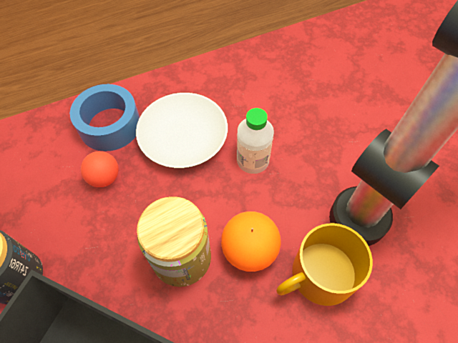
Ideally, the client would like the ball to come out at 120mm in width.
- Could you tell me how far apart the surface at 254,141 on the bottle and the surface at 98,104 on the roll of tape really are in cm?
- 30.4 centimeters
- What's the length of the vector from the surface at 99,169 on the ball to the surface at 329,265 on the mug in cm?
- 36.8 centimeters
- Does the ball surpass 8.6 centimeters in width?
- no
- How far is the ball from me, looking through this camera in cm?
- 60.5 centimeters
